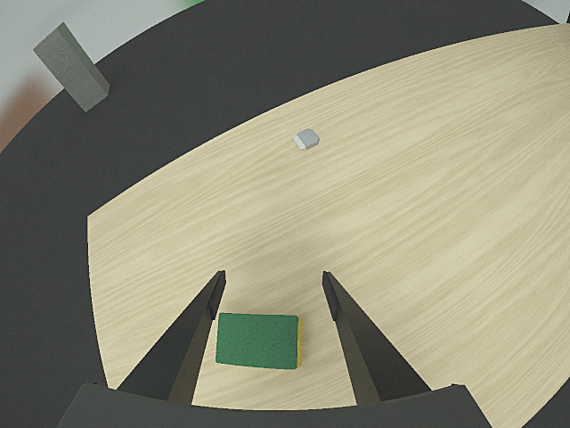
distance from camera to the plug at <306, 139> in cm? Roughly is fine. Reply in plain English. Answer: Along the camera's viewing axis, the plug at <306, 139> is 39 centimeters out.
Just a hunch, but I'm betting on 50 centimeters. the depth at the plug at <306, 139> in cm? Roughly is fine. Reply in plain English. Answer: The depth of the plug at <306, 139> is 39 centimeters.
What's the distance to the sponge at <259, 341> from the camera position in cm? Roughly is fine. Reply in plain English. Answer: The sponge at <259, 341> has a depth from the camera of 25 centimeters.
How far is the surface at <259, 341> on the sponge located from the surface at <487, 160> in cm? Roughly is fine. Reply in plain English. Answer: The vector from the surface at <259, 341> on the sponge to the surface at <487, 160> has a length of 39 centimeters.
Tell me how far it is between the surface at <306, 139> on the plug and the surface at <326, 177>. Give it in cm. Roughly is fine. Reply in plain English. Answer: The 3D distance between the surface at <306, 139> on the plug and the surface at <326, 177> comes to 7 centimeters.
